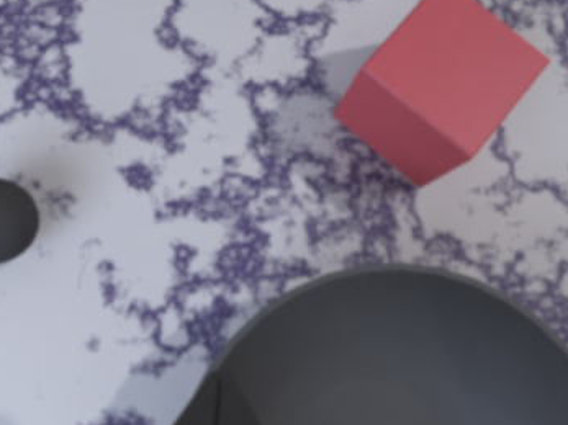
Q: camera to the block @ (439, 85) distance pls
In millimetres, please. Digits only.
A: 226
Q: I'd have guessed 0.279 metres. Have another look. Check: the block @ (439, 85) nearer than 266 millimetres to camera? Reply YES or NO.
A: YES.
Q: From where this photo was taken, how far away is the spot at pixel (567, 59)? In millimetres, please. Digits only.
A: 305
